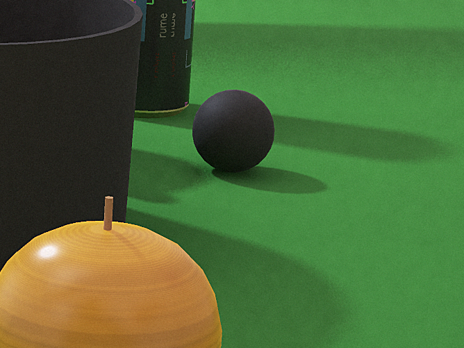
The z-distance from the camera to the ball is 89.3 centimeters.
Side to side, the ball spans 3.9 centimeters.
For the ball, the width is 3.9 centimeters.
